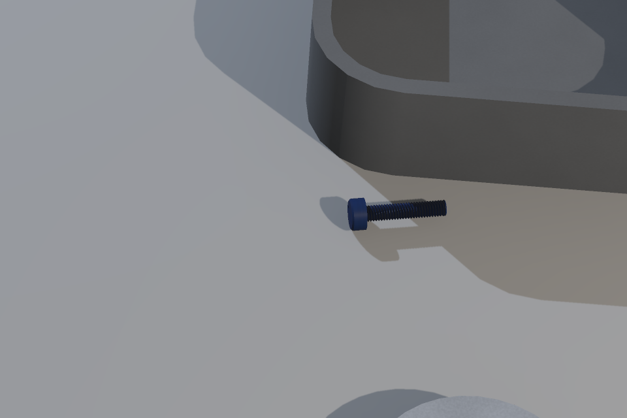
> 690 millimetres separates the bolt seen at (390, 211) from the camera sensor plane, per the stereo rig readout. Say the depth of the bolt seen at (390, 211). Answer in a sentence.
The bolt seen at (390, 211) is at a depth of 690 millimetres.
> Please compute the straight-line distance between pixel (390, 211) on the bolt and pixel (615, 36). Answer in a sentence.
In the real scene, pixel (390, 211) on the bolt and pixel (615, 36) are separated by 176 millimetres, point to point.
